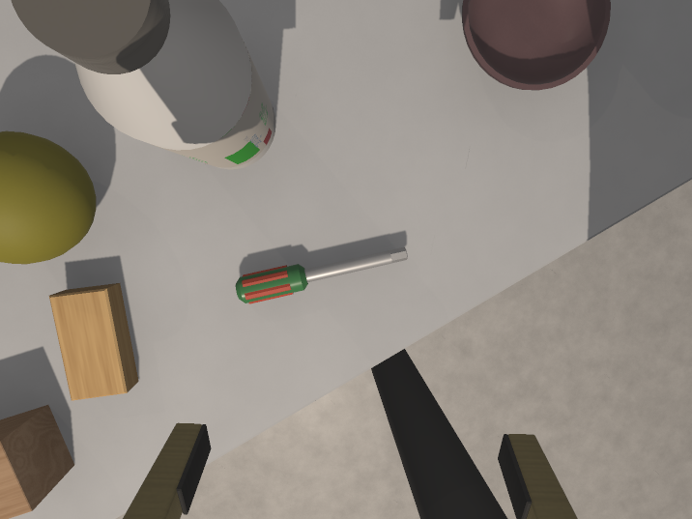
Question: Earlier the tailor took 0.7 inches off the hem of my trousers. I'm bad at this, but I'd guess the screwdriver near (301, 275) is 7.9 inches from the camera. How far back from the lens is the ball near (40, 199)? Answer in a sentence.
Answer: Its depth is about 8 inches.

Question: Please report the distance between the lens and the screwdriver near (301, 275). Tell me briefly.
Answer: Looks like 10.1 inches.

